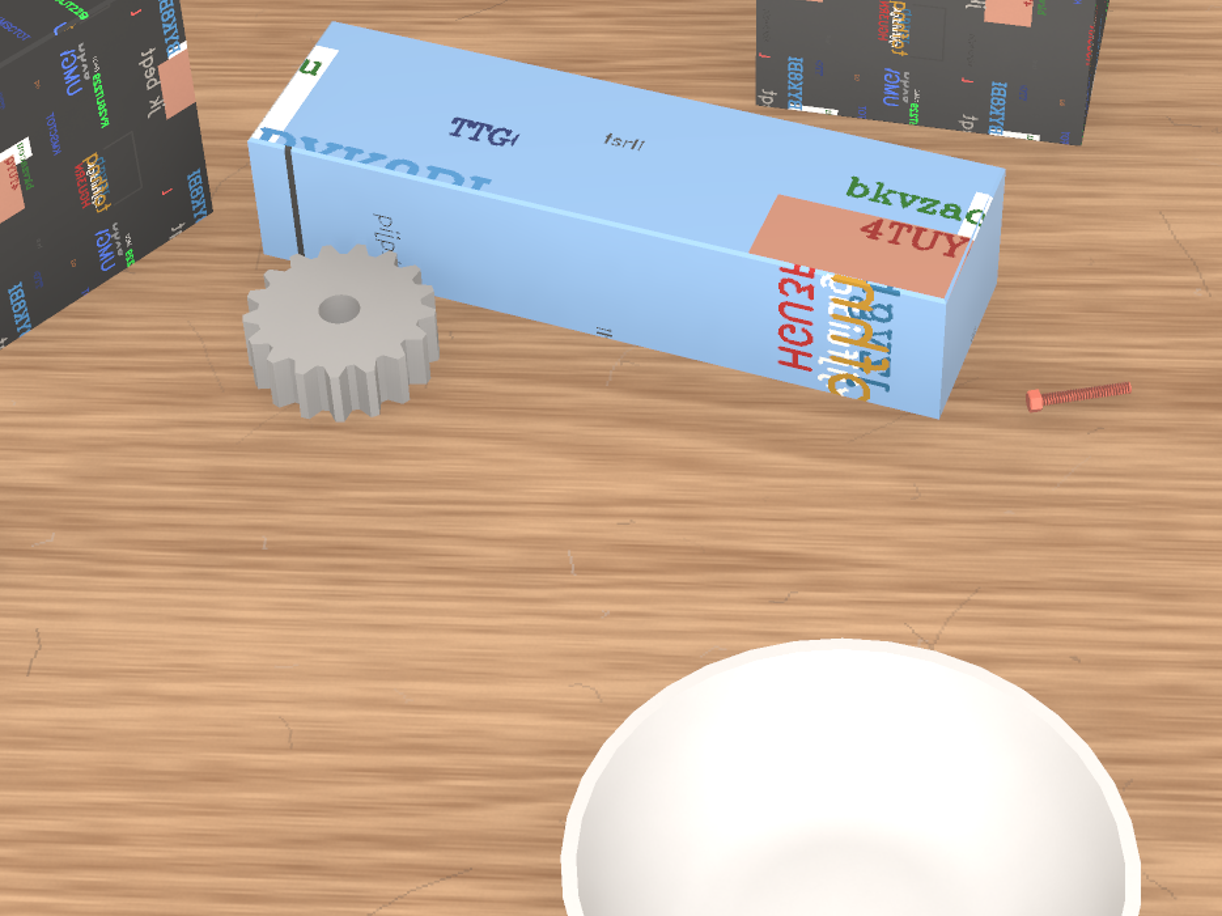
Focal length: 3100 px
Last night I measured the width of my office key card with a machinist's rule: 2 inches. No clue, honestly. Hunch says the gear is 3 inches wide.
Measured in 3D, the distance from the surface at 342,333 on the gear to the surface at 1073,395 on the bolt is 7 inches.
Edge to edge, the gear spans 2 inches.
